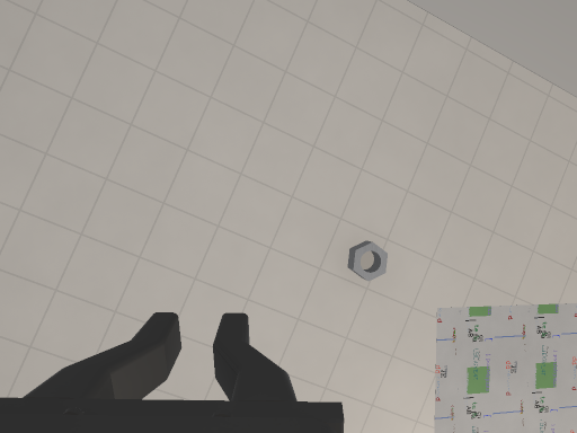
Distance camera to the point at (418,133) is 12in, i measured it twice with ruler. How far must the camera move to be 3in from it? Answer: 9in
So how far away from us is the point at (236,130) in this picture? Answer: ~11.1in
